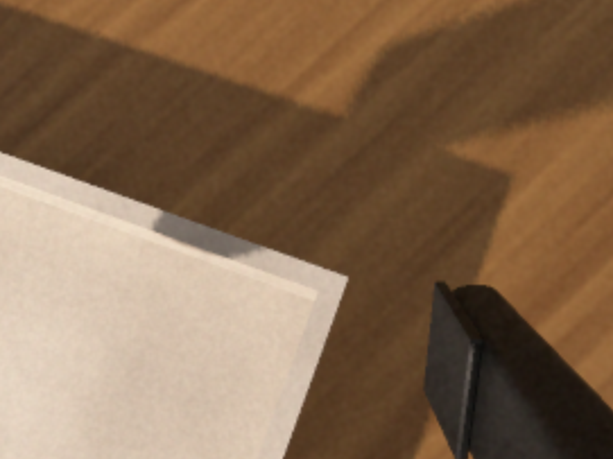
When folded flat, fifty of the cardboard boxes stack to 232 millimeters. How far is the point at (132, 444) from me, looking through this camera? Around 148 millimeters
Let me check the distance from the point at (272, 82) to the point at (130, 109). Around 27 millimeters
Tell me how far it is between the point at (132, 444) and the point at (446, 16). Around 97 millimeters
